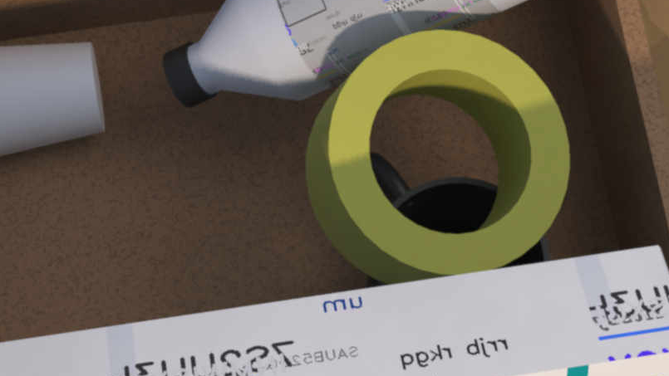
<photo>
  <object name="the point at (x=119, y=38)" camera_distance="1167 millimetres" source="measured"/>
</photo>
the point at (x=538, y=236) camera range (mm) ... 978
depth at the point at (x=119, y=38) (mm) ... 1167
